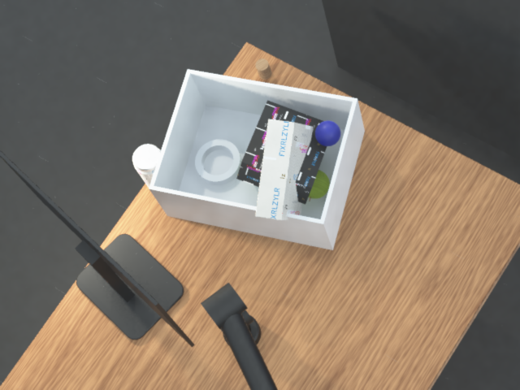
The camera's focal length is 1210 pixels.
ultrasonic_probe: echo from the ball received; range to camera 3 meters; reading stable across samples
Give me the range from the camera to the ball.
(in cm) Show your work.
Depth = 300.0 cm (given)
So the depth is 300.0 cm.
